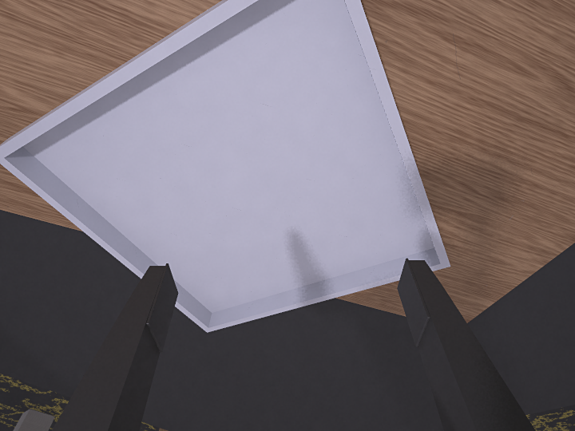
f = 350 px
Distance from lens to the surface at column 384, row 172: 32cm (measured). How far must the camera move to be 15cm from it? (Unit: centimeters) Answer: 17cm
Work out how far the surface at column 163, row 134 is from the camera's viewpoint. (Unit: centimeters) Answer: 30.3cm
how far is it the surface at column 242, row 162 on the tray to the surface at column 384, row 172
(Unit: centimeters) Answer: 12.9cm
